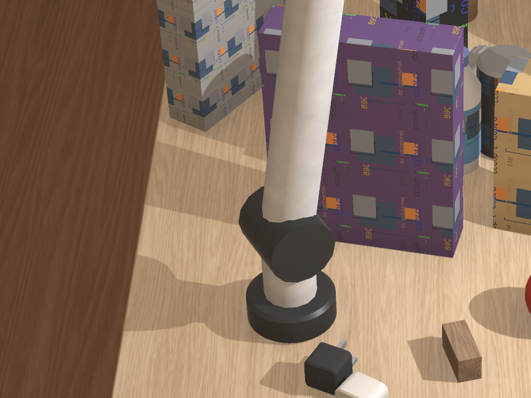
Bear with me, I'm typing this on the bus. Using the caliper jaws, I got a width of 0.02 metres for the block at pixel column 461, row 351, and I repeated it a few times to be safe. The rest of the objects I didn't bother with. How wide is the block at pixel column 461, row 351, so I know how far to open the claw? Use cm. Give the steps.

Physical span = 2.0 cm (as stated)
No estimate is needed, so the answer is 2.0 cm.
